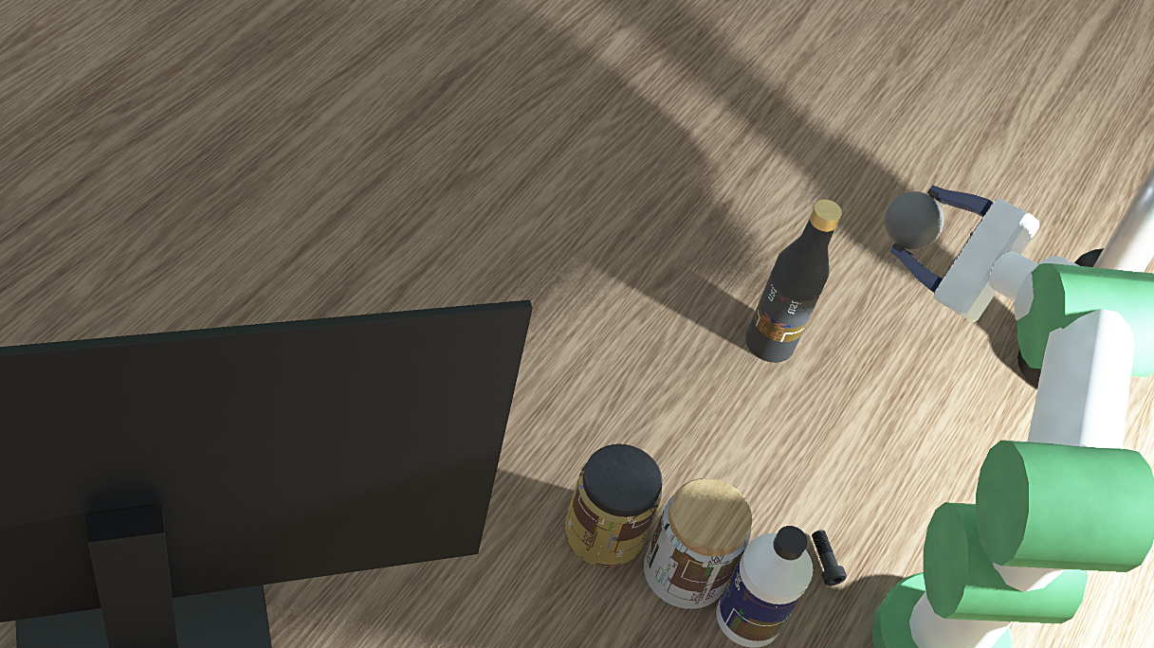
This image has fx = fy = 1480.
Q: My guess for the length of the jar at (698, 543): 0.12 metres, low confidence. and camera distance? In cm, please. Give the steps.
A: Actual span ~ 13.7 cm
Edge pixels: (668, 601), (727, 484)
Span in pixels = sqrt((727 - 668)**2 + (601 - 484)**2) = 131 px
Depth = focal length * actual span / span in pixels = 1480 * 13.7 / 131 = 154.8 cm
